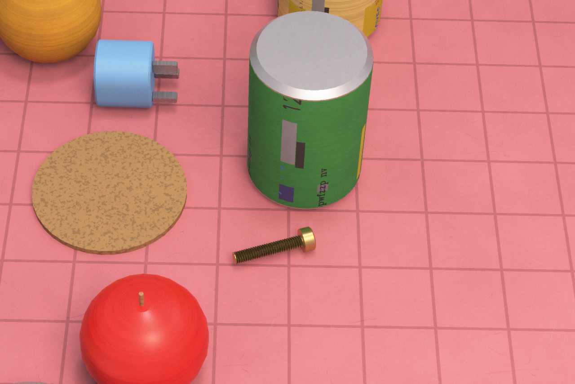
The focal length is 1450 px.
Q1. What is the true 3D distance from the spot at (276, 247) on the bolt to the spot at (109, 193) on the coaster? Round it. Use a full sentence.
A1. In the real scene, the spot at (276, 247) on the bolt and the spot at (109, 193) on the coaster are separated by 12 cm, point to point.

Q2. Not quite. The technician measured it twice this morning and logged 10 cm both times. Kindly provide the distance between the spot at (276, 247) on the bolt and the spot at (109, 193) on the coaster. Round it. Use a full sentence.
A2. As the crow flies, the spot at (276, 247) on the bolt to the spot at (109, 193) on the coaster is 10 cm.

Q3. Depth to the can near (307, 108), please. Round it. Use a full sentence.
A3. The can near (307, 108) sits 73 cm from the camera.

